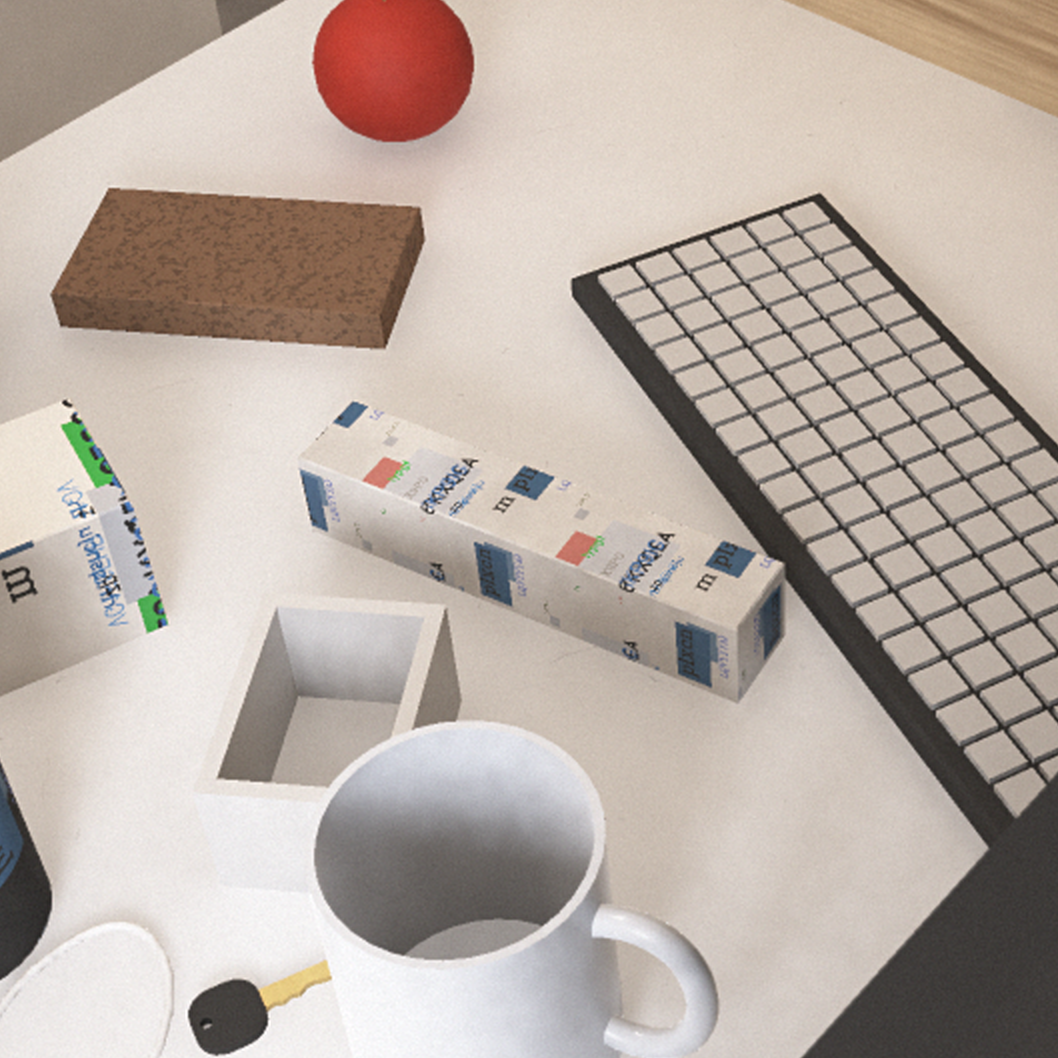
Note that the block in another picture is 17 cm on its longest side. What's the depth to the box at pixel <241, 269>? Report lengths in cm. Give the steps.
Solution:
Actual size: about 15.7 cm
Opposite edges: (71, 256), (408, 278)
Size in pixels = sqrt((408 - 71)^2 + (278 - 256)^2) = 338 px
Focal length: about 2130 px
Depth = focal length * actual size / size in pixels = 2130 * 15.7 / 338 = 98.9 cm
